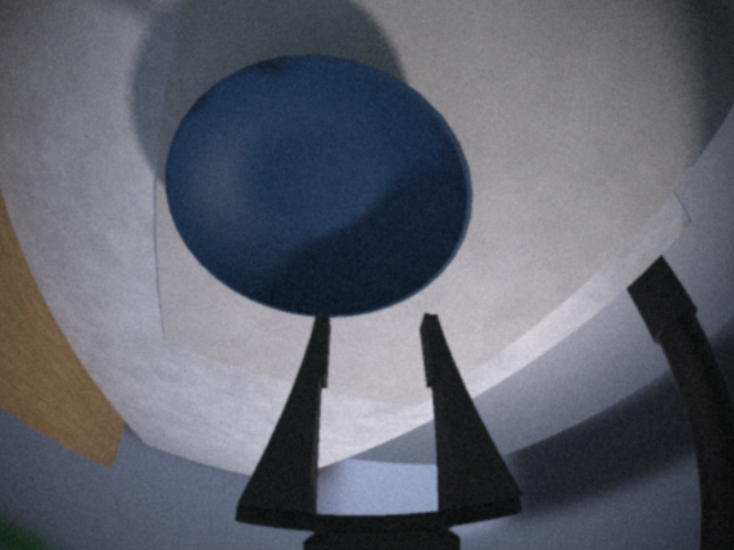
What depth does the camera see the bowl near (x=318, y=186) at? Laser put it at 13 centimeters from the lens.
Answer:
13 centimeters
